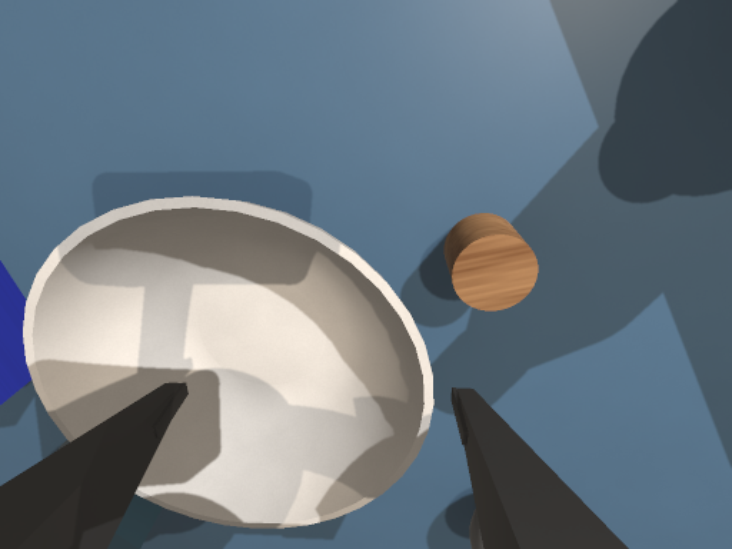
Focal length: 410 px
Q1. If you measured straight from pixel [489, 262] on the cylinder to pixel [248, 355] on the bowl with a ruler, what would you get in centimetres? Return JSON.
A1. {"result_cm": 10.7}

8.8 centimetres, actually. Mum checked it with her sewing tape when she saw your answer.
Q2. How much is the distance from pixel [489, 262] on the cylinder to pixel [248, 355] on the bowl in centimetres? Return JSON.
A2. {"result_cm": 8.8}

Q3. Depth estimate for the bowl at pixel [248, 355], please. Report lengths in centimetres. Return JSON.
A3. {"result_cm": 14.4}

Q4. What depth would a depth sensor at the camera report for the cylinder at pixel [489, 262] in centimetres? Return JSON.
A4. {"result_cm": 10.7}

